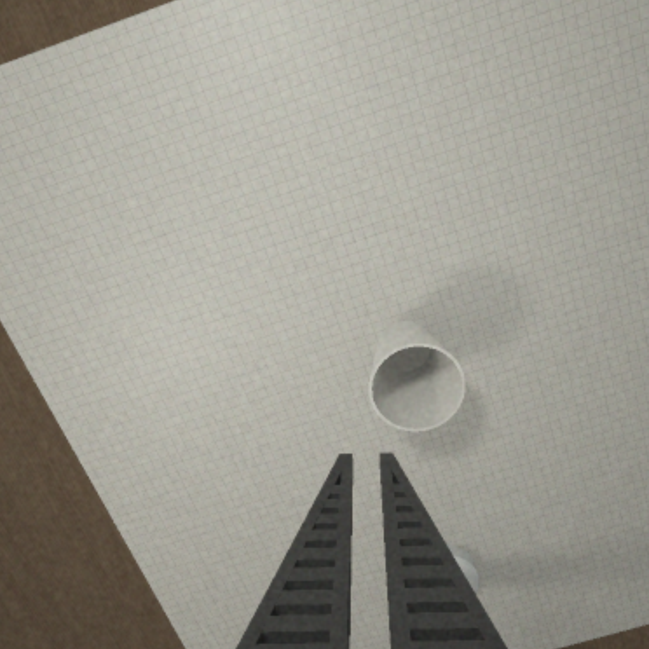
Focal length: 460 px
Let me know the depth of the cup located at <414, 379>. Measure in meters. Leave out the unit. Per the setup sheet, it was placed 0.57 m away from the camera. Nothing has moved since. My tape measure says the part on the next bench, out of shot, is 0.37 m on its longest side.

0.57

